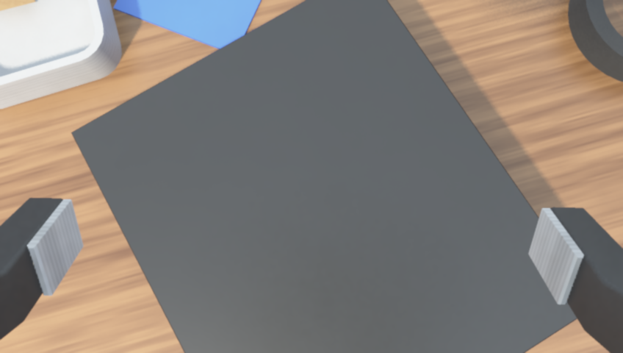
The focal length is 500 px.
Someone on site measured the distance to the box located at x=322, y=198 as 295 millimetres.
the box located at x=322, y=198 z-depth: 295 millimetres
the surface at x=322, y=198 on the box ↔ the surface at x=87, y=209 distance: 158 millimetres
